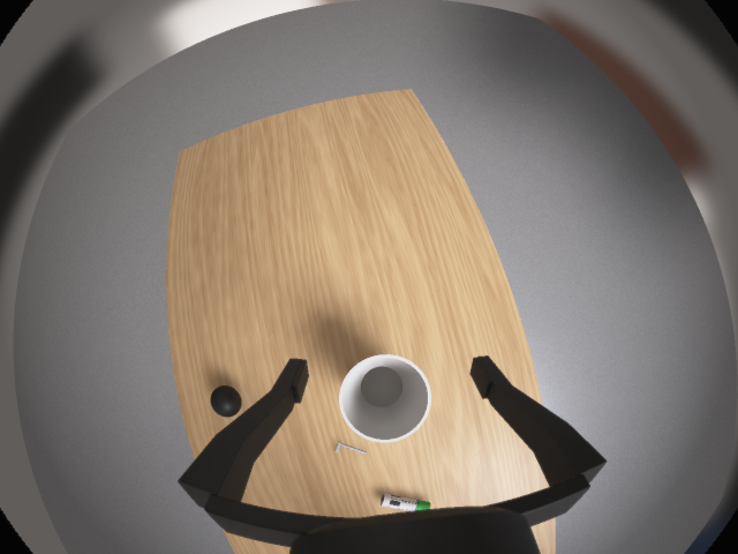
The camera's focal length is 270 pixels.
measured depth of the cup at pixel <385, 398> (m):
0.318
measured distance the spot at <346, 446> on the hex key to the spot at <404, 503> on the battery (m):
0.113
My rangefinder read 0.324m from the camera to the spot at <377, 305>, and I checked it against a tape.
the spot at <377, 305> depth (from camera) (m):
0.324
